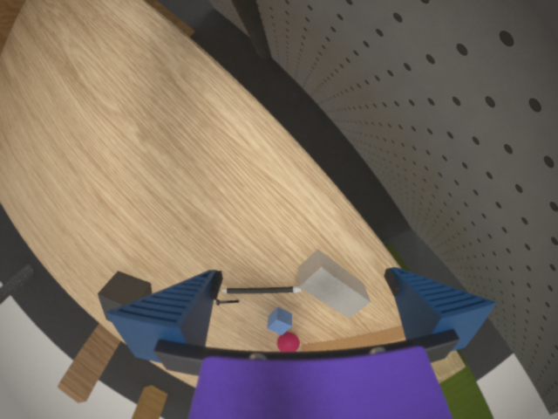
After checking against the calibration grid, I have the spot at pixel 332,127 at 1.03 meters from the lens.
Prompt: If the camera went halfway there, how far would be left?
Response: It works out to 0.515 meters.

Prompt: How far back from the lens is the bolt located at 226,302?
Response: 0.346 meters from the camera.

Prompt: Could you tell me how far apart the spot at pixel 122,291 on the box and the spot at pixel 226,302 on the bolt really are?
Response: Straight line: 0.174 meters.

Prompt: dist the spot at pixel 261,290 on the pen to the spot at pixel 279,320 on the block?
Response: 0.055 meters

